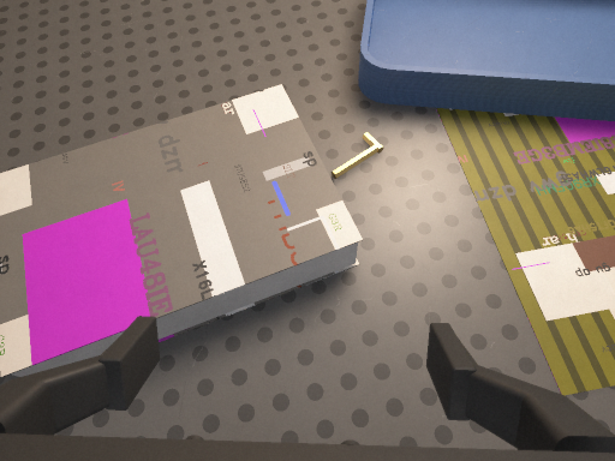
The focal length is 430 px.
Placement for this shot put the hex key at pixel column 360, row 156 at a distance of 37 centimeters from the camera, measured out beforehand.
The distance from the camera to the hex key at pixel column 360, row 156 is 37 centimeters.
